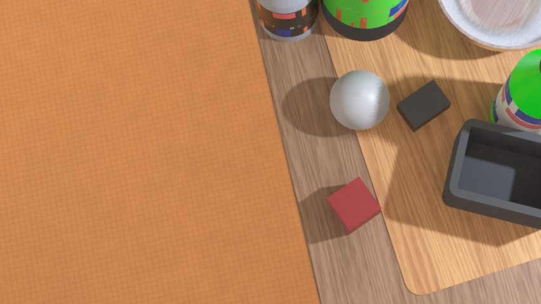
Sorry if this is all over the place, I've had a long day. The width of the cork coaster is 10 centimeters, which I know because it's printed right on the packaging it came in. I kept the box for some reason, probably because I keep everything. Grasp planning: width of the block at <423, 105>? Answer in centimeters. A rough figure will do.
3
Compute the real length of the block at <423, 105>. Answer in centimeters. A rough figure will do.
5
